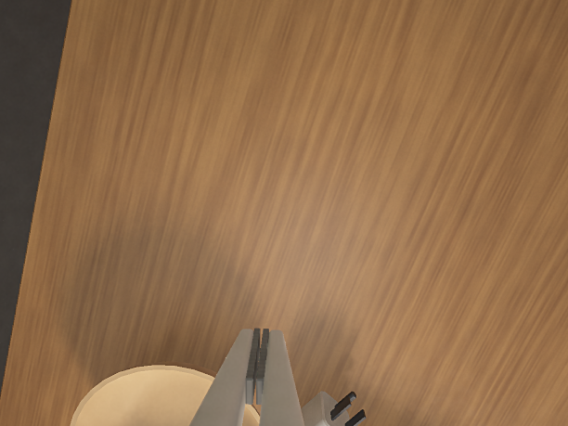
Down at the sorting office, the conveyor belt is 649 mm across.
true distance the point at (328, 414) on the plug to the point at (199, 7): 246 mm
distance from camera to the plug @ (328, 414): 216 mm
